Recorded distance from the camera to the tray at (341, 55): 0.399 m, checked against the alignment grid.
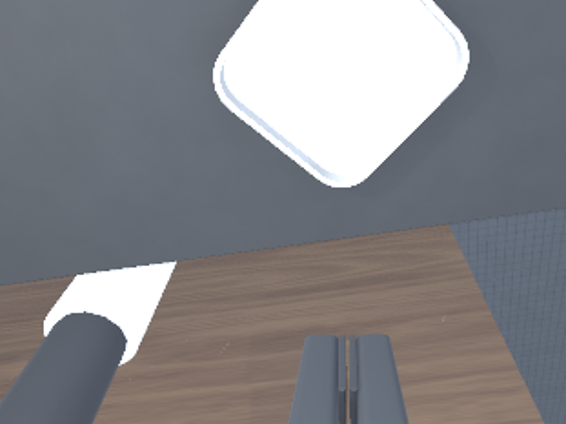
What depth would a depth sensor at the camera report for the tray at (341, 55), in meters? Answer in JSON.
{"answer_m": 0.399}
